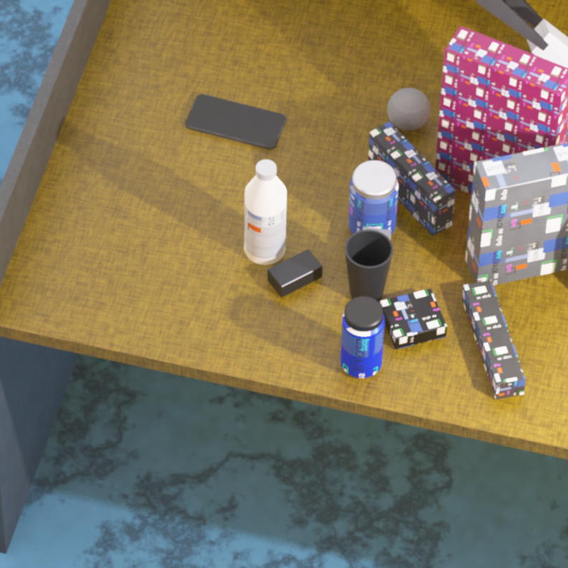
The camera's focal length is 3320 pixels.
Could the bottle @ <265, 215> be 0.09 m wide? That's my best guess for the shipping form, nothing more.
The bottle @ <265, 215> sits 4.9 m from the camera.
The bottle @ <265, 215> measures 0.06 m across.
